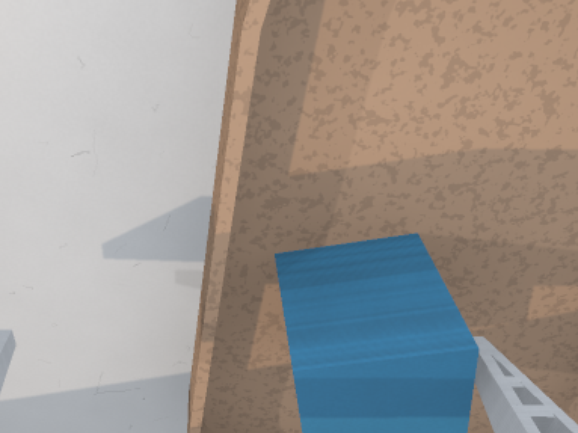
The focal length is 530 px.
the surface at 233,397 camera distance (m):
0.176
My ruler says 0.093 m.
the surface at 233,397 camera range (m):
0.093
